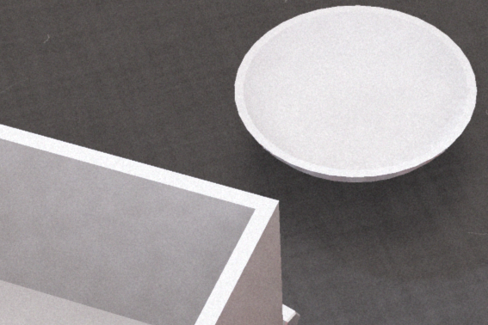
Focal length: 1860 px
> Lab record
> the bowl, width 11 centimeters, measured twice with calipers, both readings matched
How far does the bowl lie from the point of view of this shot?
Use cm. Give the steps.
Real size ≈ 11.0 cm (your figure)
Endpoints: (235, 94), (475, 94)
Apparent size = 475 - 235 = 240 px
Depth = focal length × real size / apparent size = 1860 × 11.0 / 240 = 85.2 cm
